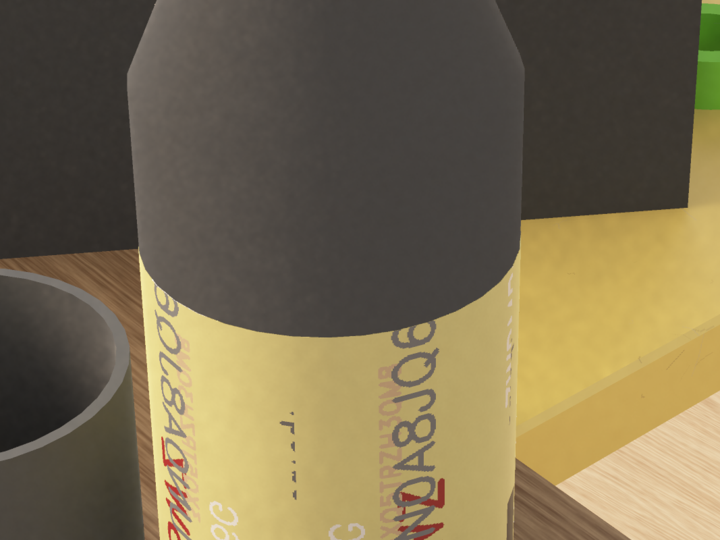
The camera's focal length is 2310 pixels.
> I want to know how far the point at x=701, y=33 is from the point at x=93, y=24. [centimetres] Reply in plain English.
I'd say 25.8 centimetres.
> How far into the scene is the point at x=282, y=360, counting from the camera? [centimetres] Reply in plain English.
Roughly 43.2 centimetres from the viewpoint.
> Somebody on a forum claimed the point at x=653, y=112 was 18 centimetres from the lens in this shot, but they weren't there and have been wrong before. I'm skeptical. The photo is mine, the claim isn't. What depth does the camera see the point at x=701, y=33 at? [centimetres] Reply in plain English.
85.9 centimetres from the camera.
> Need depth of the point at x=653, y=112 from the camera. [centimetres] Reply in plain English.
The depth is 74.9 centimetres.
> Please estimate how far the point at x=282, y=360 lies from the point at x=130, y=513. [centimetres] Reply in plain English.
Estimated: 10.9 centimetres.
